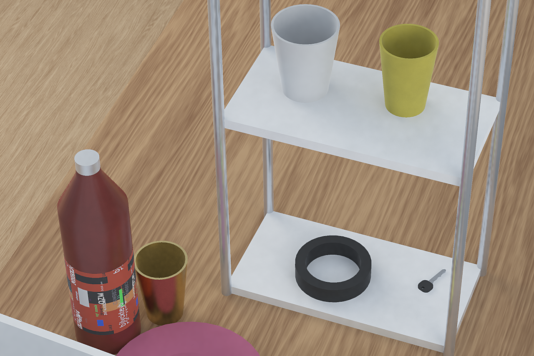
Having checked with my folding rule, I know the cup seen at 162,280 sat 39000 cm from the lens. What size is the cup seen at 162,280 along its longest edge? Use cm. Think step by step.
39000 cm can't be right, so I'll go by the picture.
Depth: about 205.7 cm
Edge pixels: (159, 241), (167, 324)
Apparent size = sqrt((167 - 159)^2 + (324 - 241)^2) = 83 px
Focal length: about 1540 px
Real size = depth * apparent size / focal length = 205.7 * 83 / 1540 = 11.1 cm
